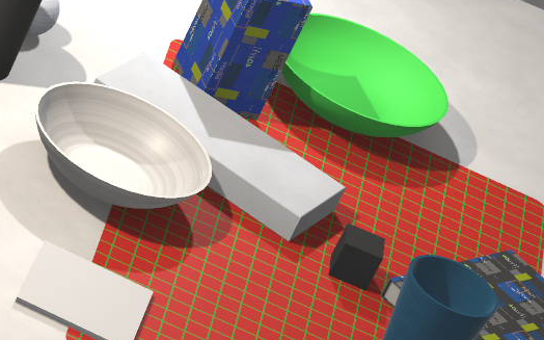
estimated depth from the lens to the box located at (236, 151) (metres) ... 3.06
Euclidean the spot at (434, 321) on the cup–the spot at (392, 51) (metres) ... 0.55
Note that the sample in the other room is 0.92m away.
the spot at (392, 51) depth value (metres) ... 3.35
